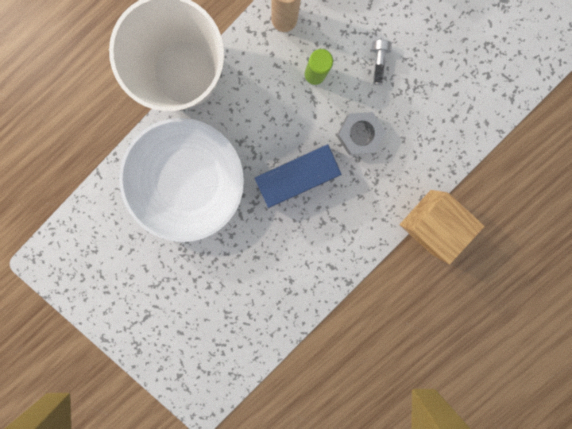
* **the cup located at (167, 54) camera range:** 47.1cm
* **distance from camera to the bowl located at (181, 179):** 48.3cm
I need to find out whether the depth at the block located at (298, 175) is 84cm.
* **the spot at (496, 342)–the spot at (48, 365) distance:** 46.6cm
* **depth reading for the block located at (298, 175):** 45.6cm
